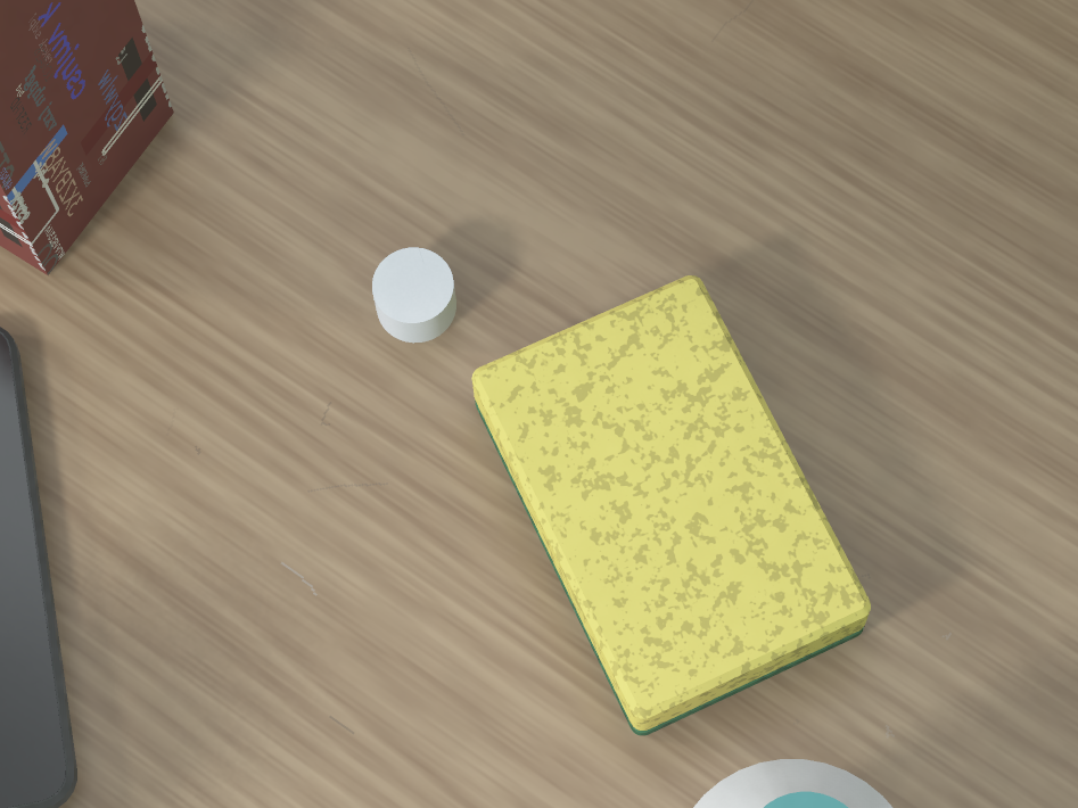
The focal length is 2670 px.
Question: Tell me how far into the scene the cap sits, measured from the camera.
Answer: 0.79 m or so.

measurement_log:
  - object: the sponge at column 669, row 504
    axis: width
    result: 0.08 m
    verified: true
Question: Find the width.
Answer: 0.08 m

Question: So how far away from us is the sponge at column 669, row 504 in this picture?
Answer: 0.8 m.

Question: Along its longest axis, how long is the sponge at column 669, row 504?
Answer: It's 0.12 m long.

